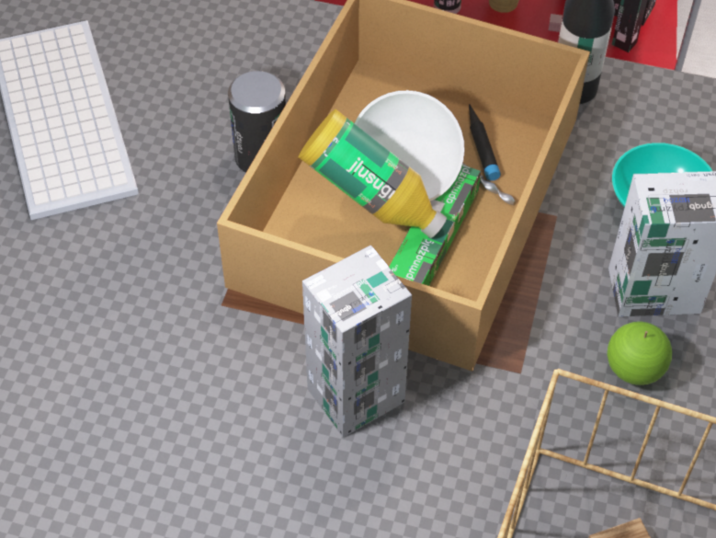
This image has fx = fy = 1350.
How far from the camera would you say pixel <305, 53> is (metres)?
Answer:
Around 1.77 m.
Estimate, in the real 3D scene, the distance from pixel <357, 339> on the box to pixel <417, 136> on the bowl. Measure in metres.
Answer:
Around 0.38 m.
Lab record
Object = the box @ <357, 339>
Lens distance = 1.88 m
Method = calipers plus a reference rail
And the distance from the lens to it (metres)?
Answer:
1.88 m.
